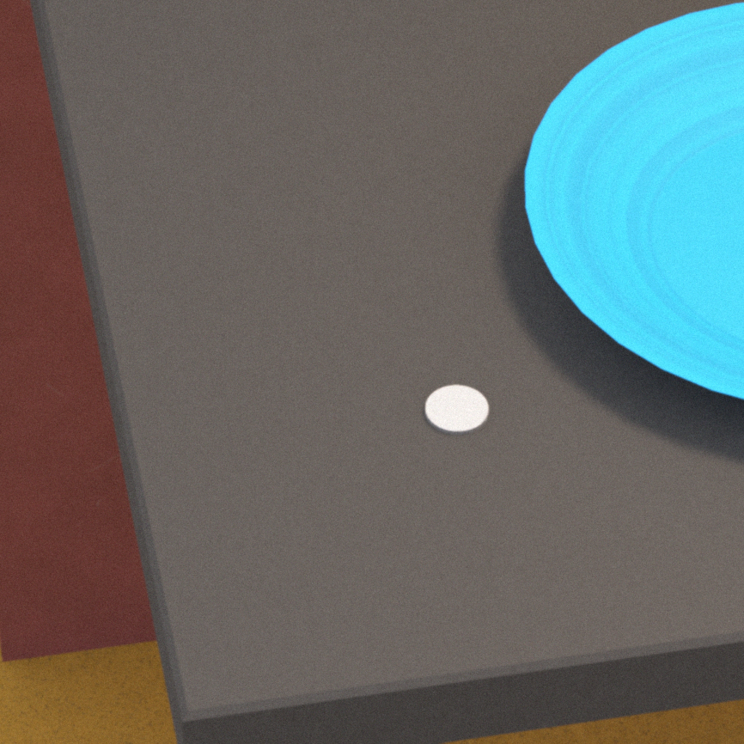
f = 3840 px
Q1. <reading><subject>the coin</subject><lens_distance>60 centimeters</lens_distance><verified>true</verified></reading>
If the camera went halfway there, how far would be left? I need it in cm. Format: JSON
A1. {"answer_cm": 30}

